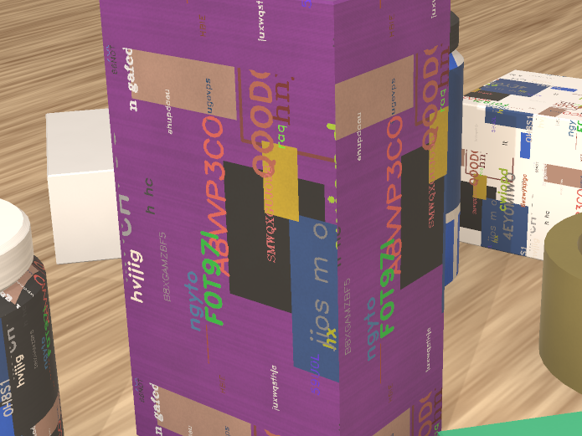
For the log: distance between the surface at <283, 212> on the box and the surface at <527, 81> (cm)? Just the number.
29.5
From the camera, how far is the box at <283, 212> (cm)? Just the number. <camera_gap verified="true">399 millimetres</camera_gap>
39.9
